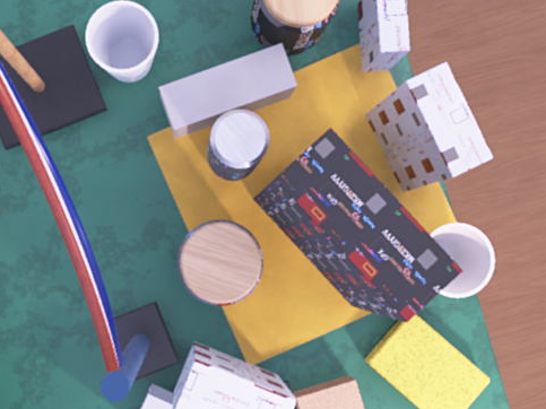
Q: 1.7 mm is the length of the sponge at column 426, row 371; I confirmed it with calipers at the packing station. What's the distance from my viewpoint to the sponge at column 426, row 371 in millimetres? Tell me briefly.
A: About 849 mm.
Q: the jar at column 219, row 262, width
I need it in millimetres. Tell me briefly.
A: My estimate is 76 mm.
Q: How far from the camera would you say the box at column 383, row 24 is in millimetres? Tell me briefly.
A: The camera is 798 mm from the box at column 383, row 24.
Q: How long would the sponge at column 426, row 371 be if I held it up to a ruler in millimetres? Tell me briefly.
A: I think there's been a mix-up: it looks like 109 mm, not 1.7 mm.
